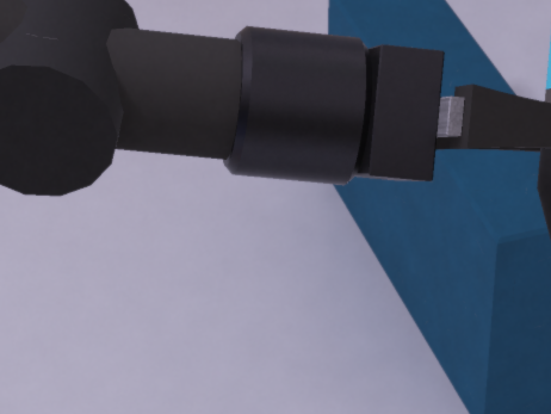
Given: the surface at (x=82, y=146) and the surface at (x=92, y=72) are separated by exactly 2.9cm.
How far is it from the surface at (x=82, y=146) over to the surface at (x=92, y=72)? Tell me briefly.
From what you told me, 2.9cm.
